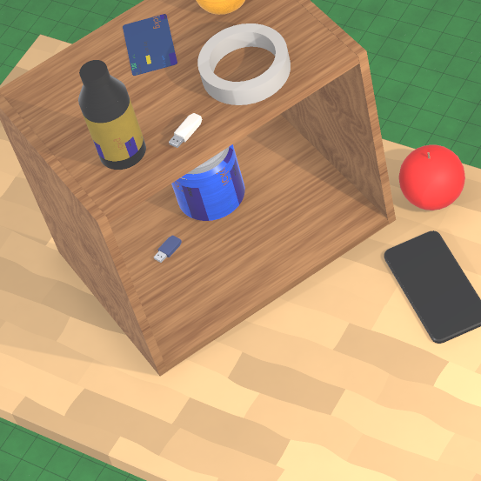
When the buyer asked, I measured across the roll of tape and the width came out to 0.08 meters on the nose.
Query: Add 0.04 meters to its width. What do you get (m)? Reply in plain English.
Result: That would be 0.12 meters.
